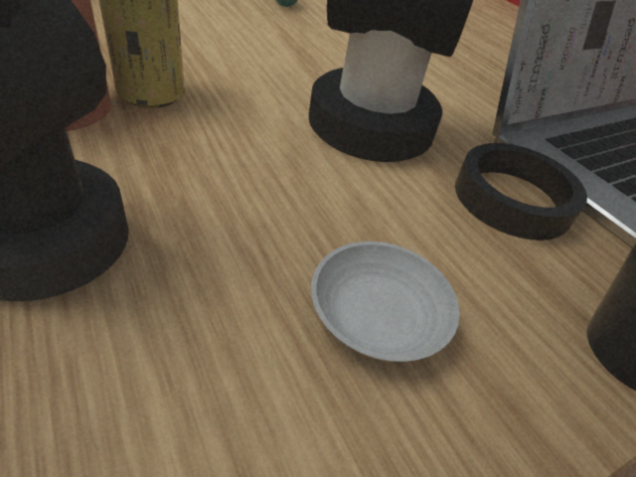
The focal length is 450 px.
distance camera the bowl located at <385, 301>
10.7 inches
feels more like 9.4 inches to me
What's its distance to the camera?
10.7 inches
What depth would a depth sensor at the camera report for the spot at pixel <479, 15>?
29.5 inches
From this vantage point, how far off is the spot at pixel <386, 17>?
12.7 inches
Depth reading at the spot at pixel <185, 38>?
20.6 inches
